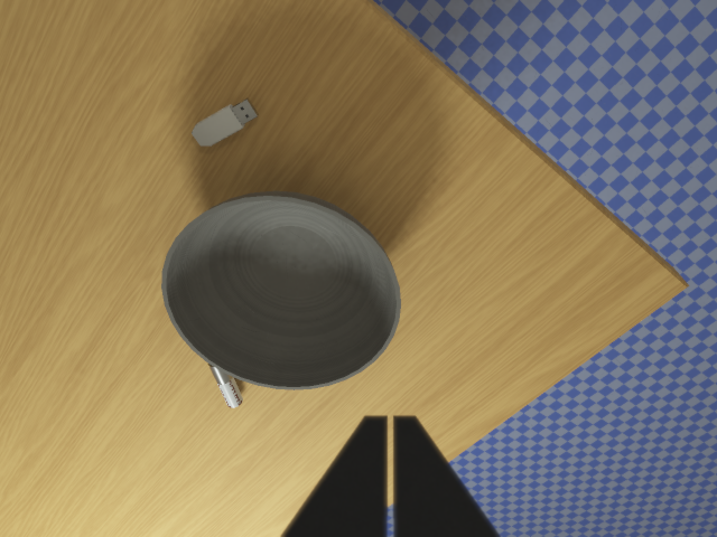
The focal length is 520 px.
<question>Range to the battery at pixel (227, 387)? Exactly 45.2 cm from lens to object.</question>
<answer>45.2 cm</answer>
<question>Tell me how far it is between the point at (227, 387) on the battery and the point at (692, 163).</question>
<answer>approximately 98.2 cm</answer>
